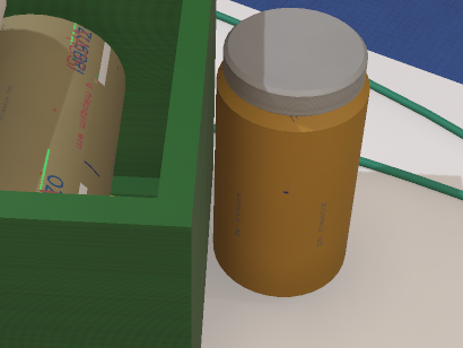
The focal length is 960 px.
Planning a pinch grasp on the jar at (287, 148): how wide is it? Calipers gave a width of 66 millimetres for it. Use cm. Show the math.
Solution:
Actual size = 6.6 cm (given)
No estimate is needed, so the answer is 6.6 cm.
